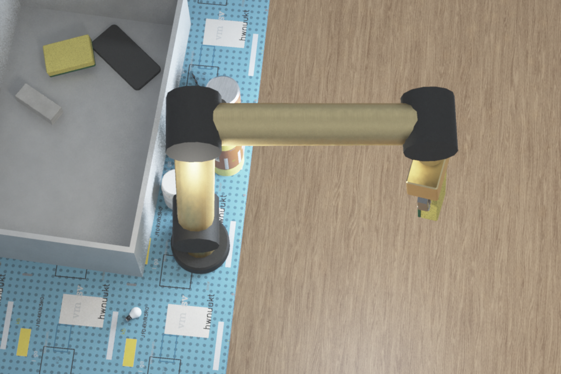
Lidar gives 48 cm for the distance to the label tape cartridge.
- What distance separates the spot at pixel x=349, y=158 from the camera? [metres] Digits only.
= 4.19
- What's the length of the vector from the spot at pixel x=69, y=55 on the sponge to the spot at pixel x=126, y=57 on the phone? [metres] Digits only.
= 0.13
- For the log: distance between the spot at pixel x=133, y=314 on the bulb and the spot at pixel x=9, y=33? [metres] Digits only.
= 0.71
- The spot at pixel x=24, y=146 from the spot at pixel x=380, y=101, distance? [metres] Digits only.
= 1.32
